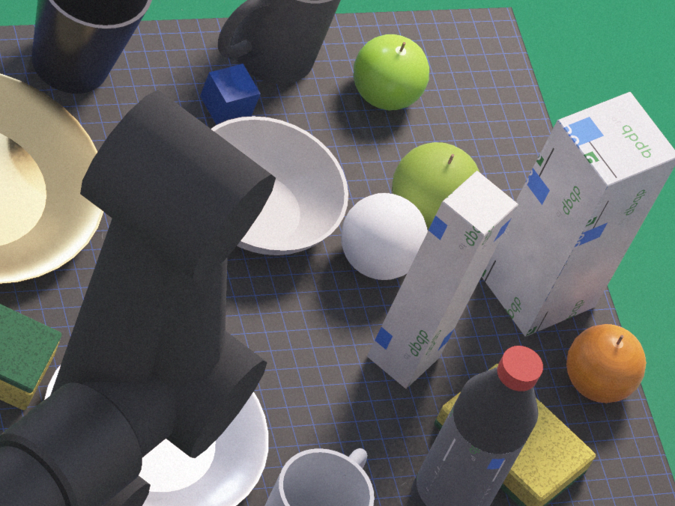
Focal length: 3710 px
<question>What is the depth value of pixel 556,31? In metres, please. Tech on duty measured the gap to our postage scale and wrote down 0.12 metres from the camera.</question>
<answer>3.97 metres</answer>
